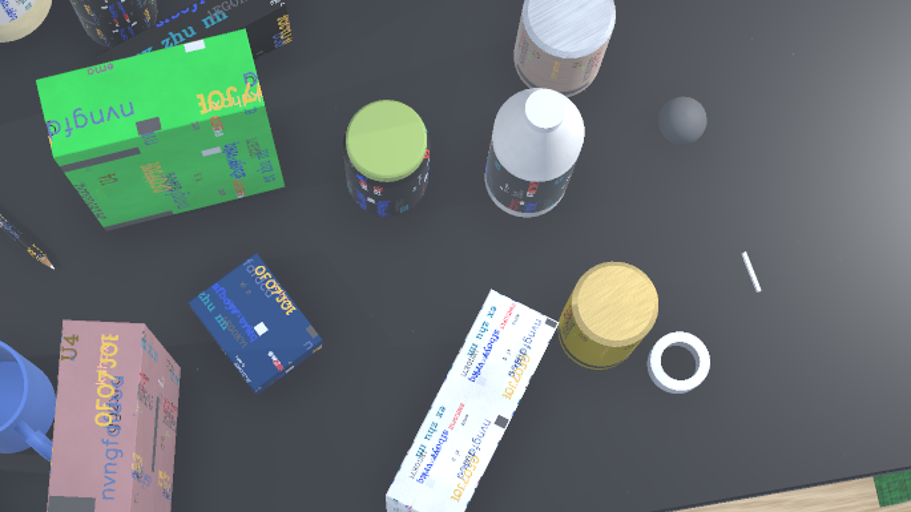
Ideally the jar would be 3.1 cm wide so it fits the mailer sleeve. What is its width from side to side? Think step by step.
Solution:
Depth ≈ 131.6 cm
Edges: (345, 158), (428, 158)
Size in the image = 428 − 345 = 83 px
Focal length ≈ 1700 px
Physical size = depth × size in the image ÷ focal length = 131.6 × 83 ÷ 1700 = 6.4 cm
